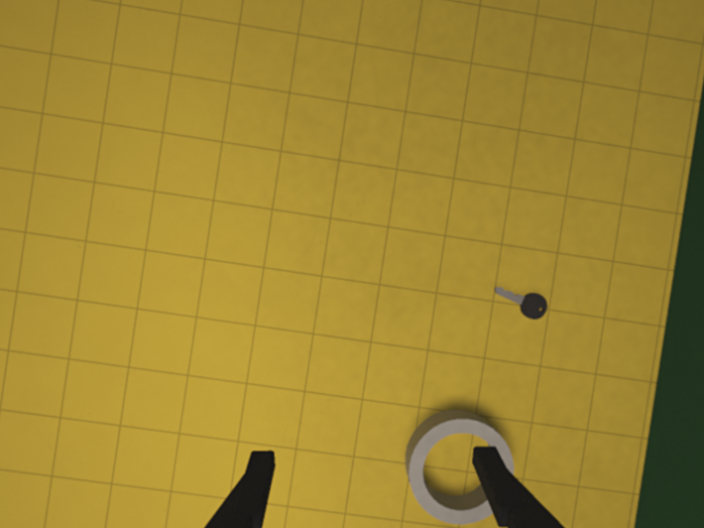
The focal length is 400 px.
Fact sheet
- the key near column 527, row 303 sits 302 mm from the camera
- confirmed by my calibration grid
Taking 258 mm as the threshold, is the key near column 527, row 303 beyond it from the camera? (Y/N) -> Y
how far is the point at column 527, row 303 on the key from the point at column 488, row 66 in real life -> 182 mm
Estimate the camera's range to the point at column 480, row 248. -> 303 mm
